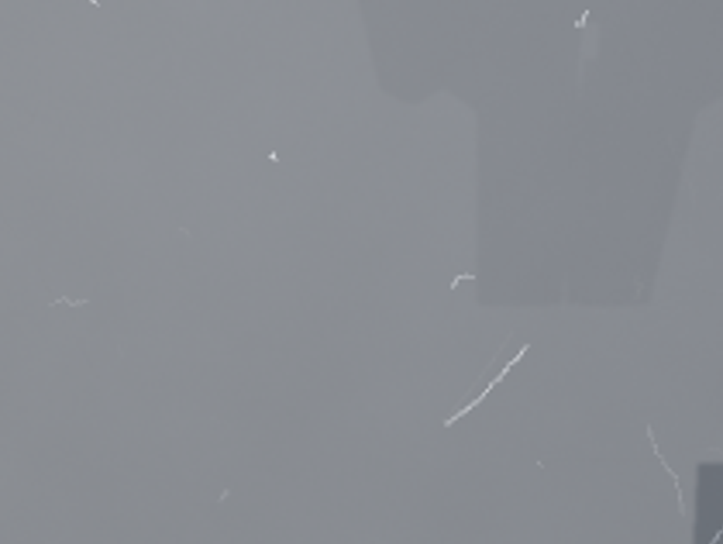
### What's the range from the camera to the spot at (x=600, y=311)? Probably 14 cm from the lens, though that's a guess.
Approx. 19.9 cm.

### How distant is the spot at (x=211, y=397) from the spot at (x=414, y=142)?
Approx. 4.8 cm.

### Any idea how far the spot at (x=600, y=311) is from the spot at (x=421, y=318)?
Approx. 2.5 cm.

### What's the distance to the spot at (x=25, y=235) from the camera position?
Approx. 20.5 cm.

